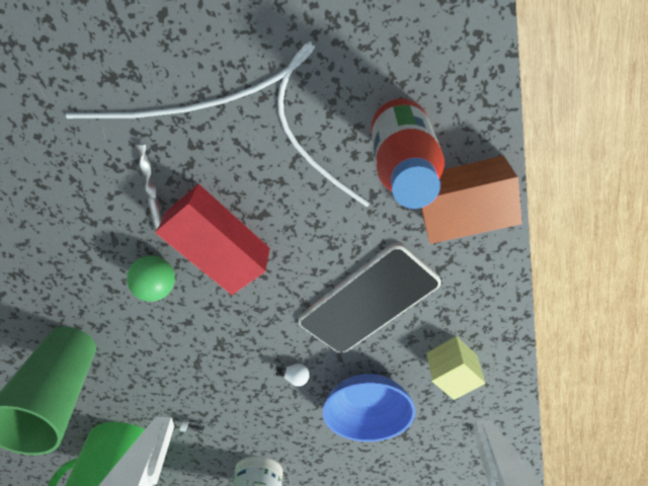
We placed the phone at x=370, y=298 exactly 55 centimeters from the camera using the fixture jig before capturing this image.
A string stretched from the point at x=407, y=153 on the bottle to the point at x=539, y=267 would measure 159 centimeters.
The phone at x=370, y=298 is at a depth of 55 centimeters.
